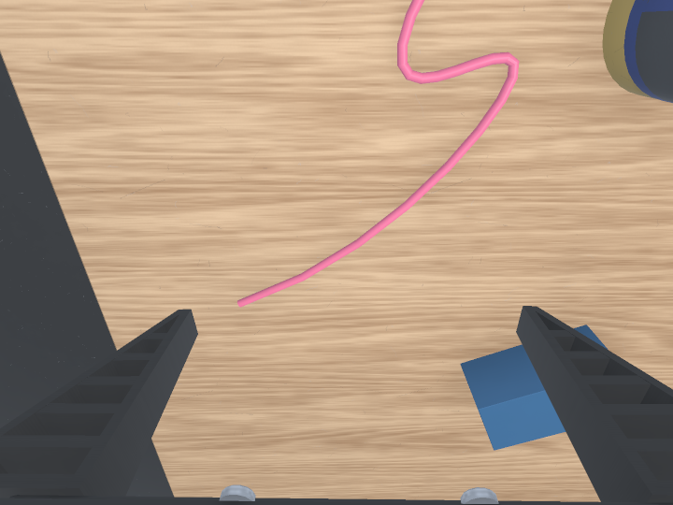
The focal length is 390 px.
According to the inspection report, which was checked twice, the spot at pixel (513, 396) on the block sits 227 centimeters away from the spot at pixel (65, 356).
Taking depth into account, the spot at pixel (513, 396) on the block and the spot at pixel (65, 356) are 227 centimeters apart.
